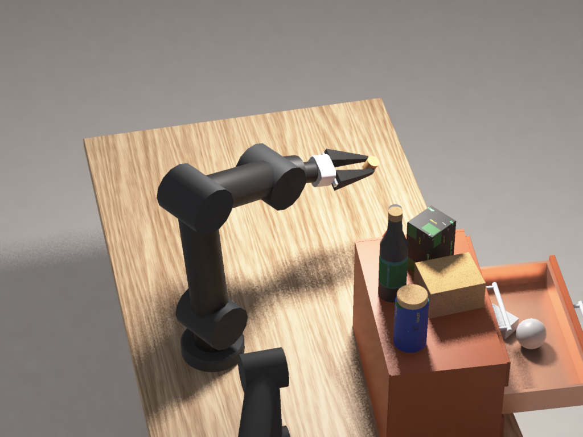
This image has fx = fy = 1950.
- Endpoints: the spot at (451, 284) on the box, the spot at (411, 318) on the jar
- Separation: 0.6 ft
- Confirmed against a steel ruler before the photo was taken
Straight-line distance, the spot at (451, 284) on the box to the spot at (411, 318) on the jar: 0.6 ft.
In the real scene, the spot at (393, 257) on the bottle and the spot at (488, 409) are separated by 1.4 ft, point to point.
